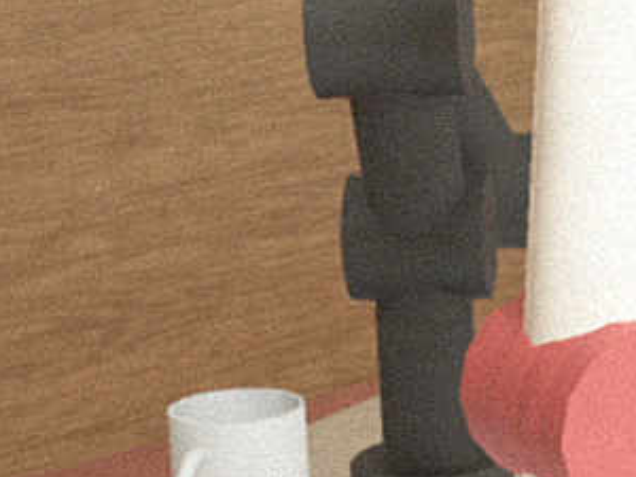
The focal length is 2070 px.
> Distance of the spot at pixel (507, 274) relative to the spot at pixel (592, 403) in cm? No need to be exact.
around 474cm
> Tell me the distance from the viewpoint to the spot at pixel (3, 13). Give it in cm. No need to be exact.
around 454cm
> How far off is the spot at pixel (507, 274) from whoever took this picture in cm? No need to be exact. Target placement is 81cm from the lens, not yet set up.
around 570cm
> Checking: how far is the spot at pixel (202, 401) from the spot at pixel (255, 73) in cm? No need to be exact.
around 364cm
